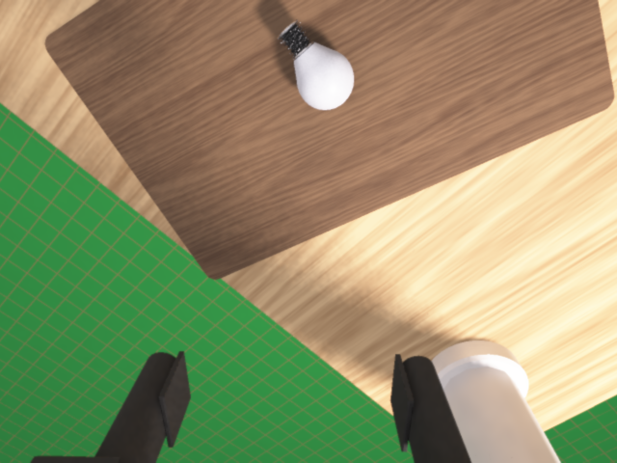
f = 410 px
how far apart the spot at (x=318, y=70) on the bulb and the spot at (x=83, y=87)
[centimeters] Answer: 16.9 cm.
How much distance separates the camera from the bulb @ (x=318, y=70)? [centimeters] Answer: 24.3 cm.
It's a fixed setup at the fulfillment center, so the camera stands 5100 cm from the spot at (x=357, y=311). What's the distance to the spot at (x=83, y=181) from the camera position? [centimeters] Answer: 97.3 cm.
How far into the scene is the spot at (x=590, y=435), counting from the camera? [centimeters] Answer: 132.7 cm.
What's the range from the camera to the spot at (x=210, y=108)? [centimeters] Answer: 28.7 cm.
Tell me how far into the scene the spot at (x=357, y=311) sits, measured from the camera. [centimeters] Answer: 5100 cm can't be right. It looks like about 36.5 cm.
